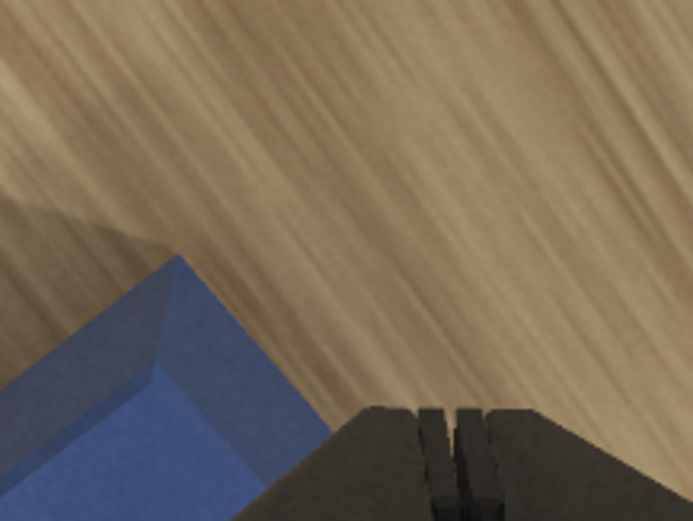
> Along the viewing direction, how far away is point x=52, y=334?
About 0.21 m.
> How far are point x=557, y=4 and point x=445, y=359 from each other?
About 0.05 m.
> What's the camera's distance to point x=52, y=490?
About 0.175 m.
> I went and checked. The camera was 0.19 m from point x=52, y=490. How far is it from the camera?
0.19 m.
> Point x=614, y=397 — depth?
About 0.234 m.
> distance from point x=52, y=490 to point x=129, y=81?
About 0.059 m.
